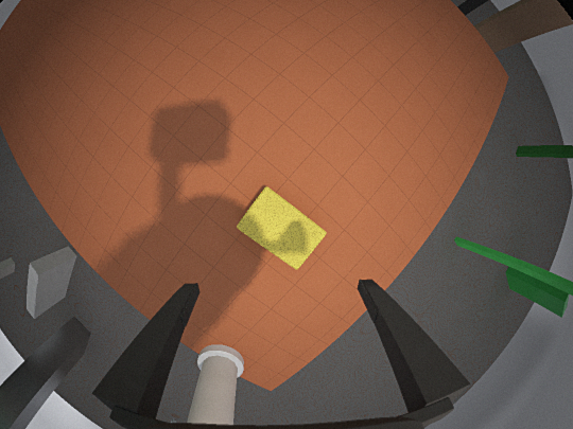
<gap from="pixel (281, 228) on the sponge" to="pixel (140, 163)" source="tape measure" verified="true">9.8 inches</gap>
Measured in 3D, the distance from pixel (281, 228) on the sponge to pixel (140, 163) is 9.8 inches.
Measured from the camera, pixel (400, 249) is 14.5 inches away.
